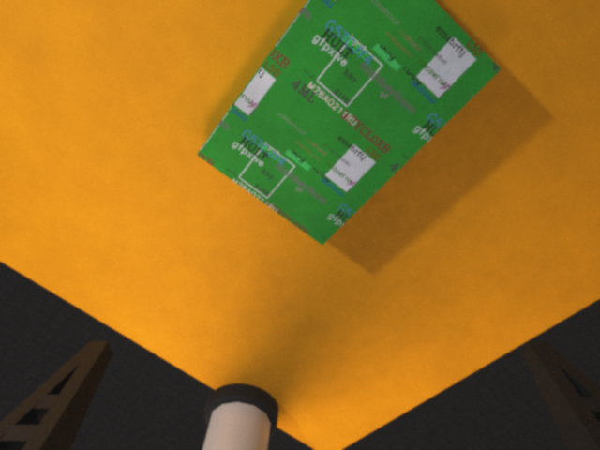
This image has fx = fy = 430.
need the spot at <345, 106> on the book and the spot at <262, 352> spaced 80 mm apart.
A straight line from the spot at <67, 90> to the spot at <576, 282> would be 488 mm long.
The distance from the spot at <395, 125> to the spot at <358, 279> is 169 mm.
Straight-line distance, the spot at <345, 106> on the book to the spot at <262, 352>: 298 mm.
